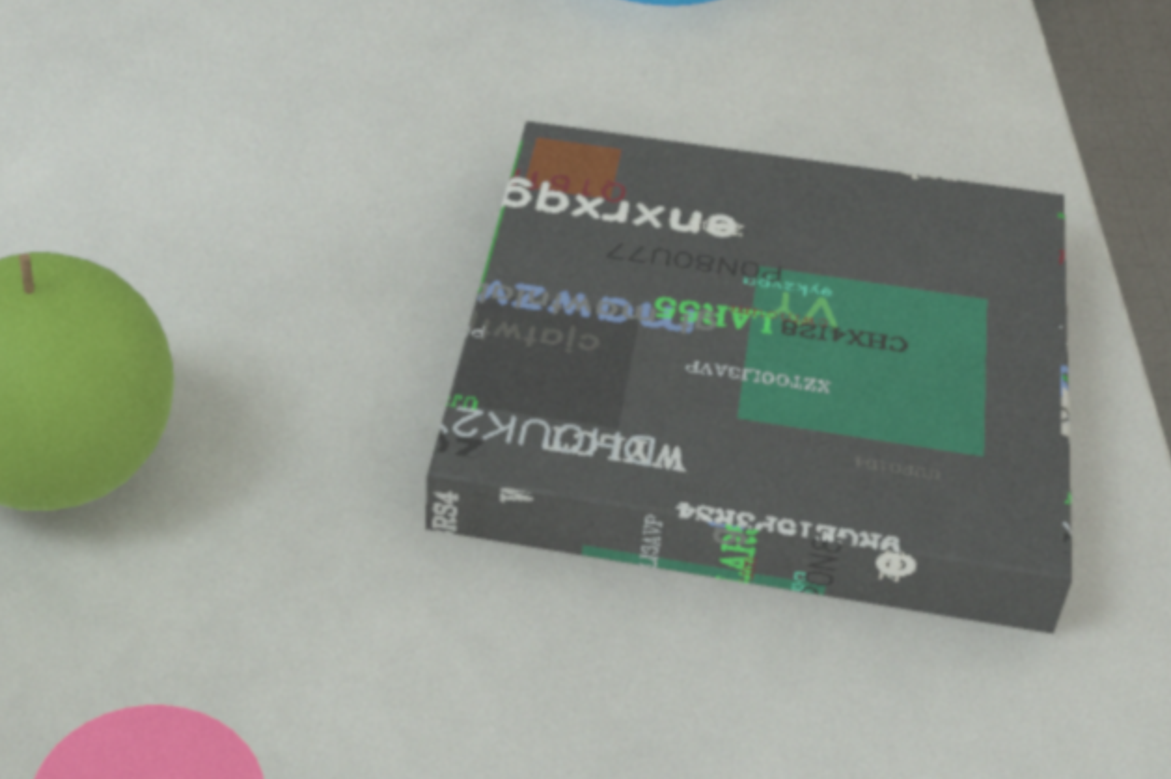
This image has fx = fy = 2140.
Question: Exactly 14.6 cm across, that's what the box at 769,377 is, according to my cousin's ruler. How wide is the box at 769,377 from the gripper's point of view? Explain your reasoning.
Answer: Physical span = 14.6 cm (your figure)
Answer: 14.6 cm
